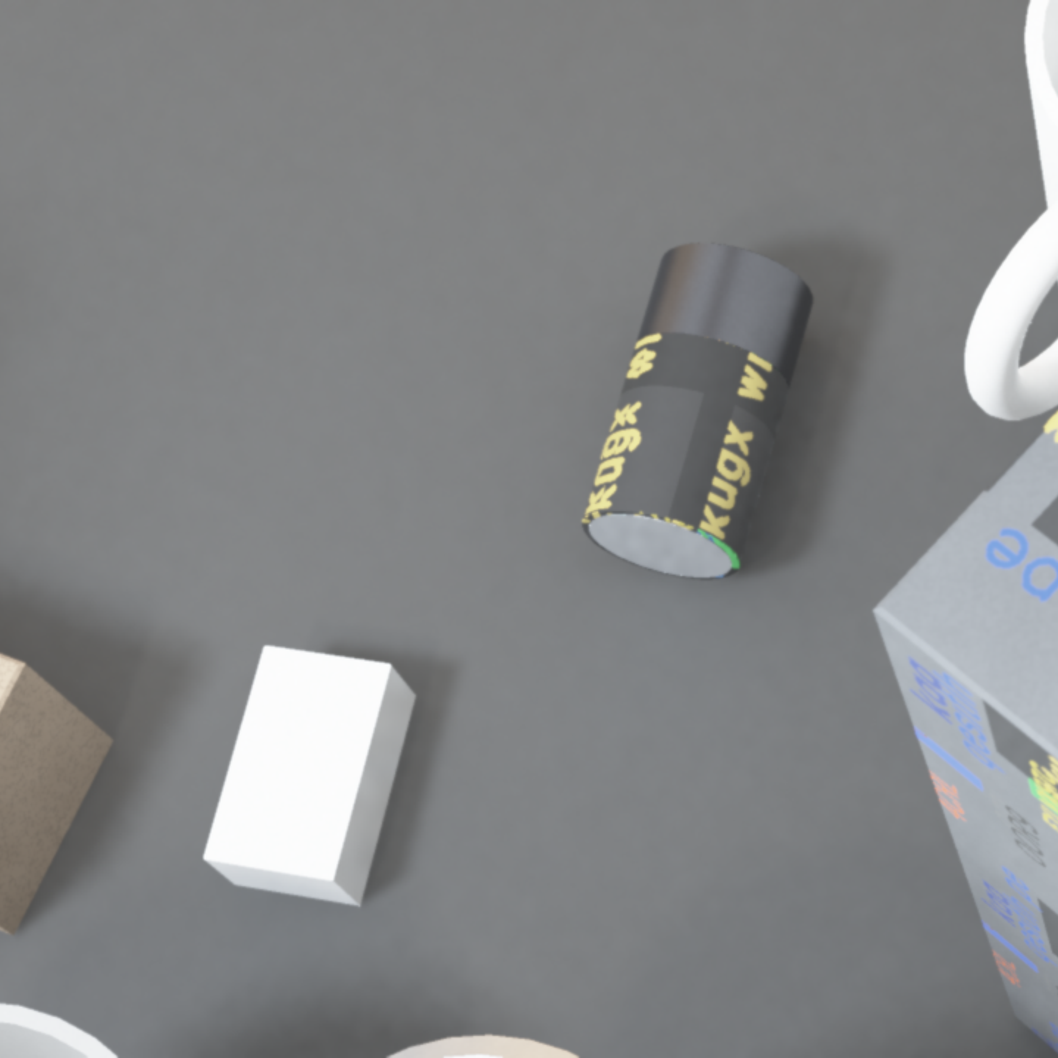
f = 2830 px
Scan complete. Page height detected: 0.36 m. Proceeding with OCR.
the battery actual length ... 0.07 m
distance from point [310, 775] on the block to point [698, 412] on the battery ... 0.11 m
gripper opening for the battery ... 0.03 m
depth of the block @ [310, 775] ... 0.56 m
